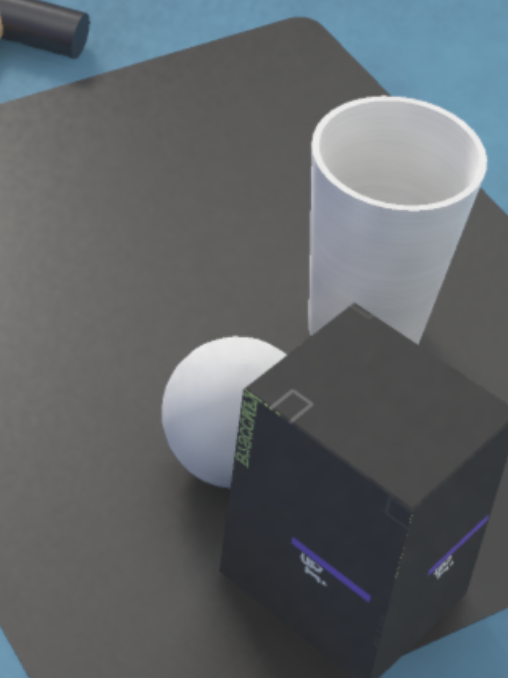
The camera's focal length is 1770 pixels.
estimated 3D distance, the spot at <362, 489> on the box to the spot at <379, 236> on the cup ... 15 cm
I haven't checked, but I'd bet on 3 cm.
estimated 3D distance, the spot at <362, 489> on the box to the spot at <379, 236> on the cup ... 15 cm
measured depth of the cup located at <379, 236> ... 78 cm
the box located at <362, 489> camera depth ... 66 cm
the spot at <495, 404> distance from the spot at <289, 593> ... 12 cm
